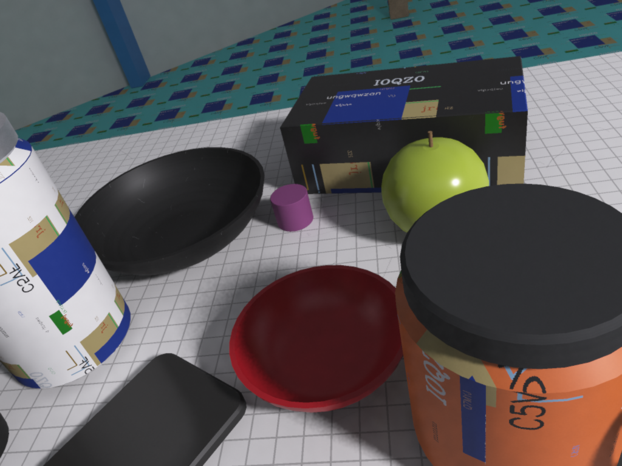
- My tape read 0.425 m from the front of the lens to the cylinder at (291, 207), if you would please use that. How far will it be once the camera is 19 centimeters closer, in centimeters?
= 23.5
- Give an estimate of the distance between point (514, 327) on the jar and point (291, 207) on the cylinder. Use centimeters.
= 27.5
